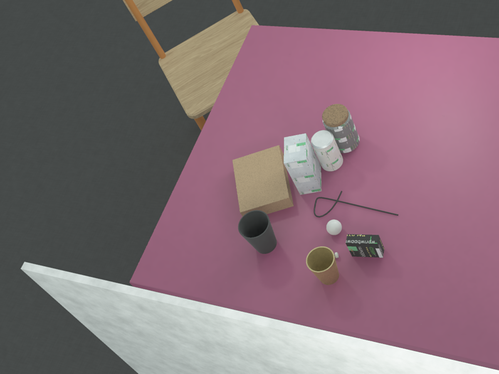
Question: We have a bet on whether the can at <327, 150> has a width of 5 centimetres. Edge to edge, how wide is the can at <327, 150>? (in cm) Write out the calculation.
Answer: Depth ≈ 246.0 cm
Endpoints: (317, 155), (337, 146)
Apparent size = √((337 − 317)² + (155 − 146)²) = 22 px
Focal length ≈ 870 px
Real size = depth × apparent size / focal length = 246.0 × 22 / 870 = 6.2 cm
